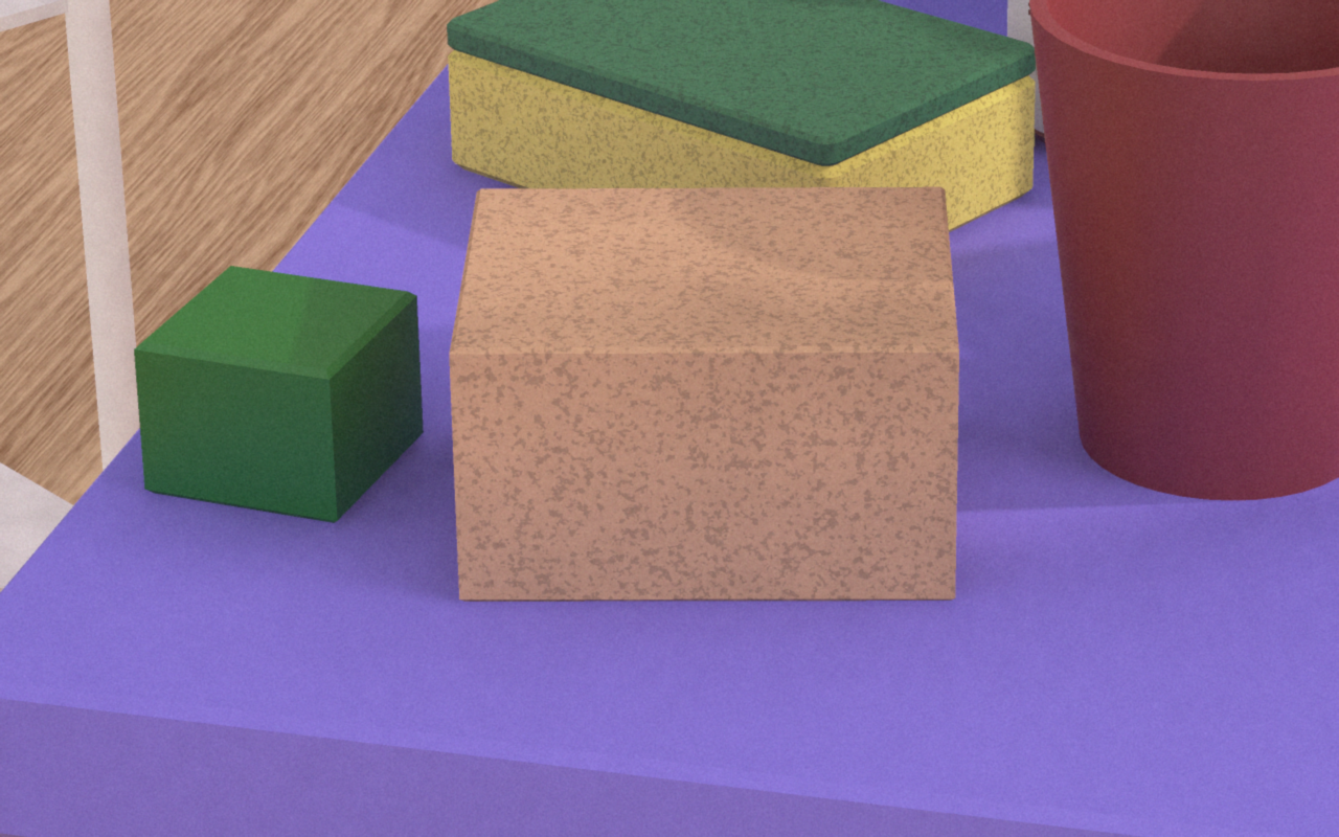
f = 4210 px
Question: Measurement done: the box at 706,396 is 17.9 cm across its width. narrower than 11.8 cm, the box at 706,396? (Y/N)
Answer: N

